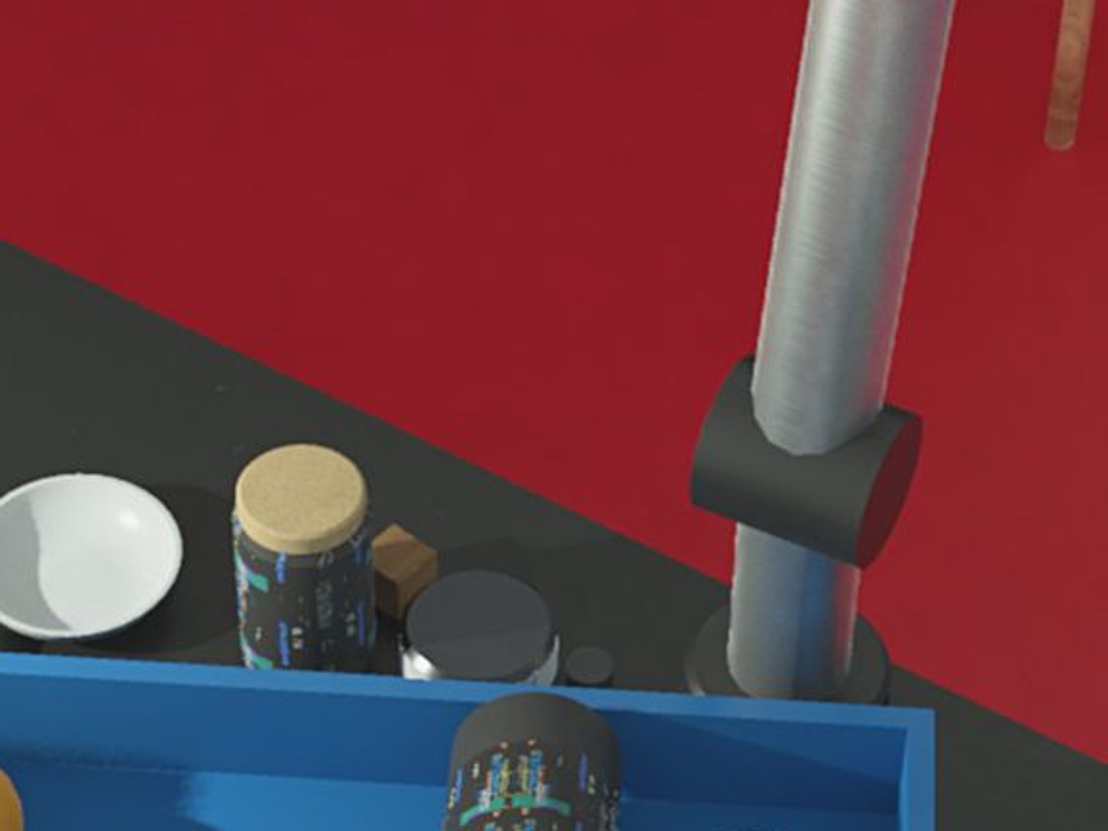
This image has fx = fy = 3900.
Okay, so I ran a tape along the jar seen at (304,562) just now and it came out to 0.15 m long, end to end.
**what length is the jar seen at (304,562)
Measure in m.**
0.15

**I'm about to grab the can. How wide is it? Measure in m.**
0.1

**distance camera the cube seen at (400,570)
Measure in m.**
2.58

